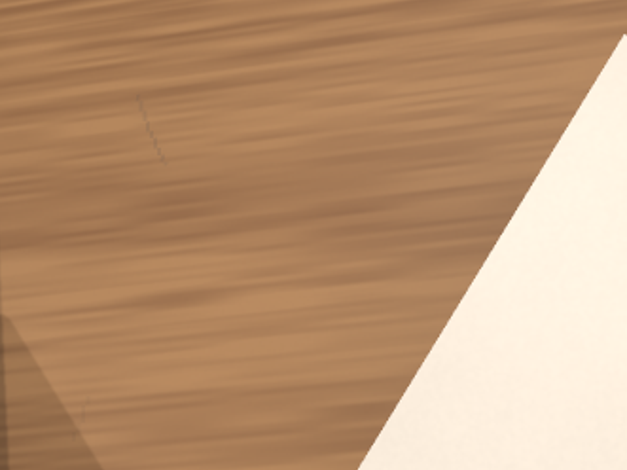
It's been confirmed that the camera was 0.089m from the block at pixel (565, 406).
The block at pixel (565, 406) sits 0.089m from the camera.
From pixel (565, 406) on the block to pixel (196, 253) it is 0.075m.
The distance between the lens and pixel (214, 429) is 0.135m.
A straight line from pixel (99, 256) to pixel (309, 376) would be 0.044m long.
